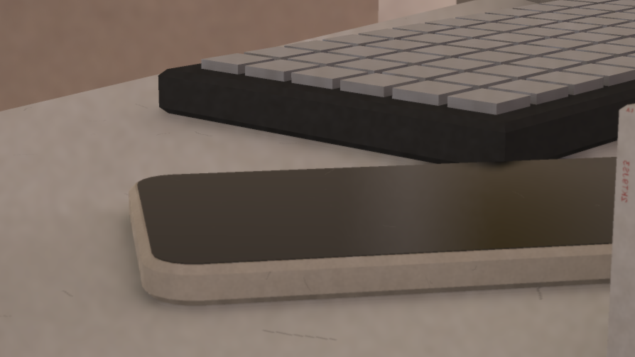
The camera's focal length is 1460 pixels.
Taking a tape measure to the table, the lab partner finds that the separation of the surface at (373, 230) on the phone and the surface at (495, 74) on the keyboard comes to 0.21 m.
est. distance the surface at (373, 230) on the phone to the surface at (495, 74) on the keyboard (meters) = 0.21
